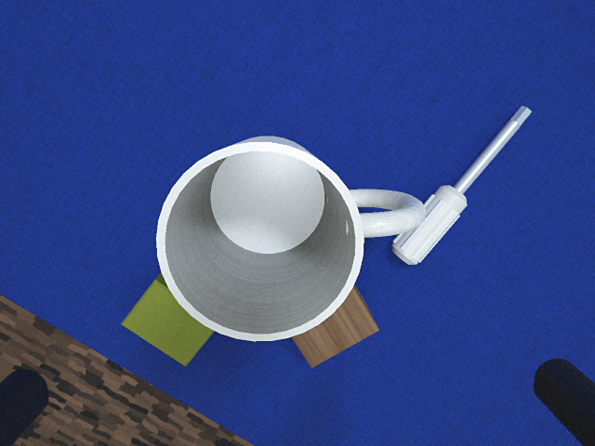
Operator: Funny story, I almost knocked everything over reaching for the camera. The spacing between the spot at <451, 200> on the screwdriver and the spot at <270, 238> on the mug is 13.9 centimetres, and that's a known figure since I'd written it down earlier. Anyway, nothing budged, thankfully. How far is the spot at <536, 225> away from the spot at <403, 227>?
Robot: 19 centimetres
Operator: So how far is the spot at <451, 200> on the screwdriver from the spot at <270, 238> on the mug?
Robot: 13.9 centimetres
